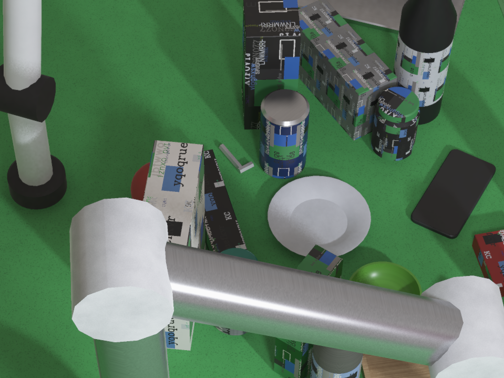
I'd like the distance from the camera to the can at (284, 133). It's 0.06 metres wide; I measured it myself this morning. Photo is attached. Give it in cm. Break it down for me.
Actual size = 6.0 cm (your figure)
Endpoints: (260, 133), (307, 135)
Size in the image = √((307 - 260)² + (135 - 133)²) = 47 px
Focal length ≈ 1430 px
Depth = focal length · actual size / size in the image = 1430 · 6.0 / 47 = 182.6 cm
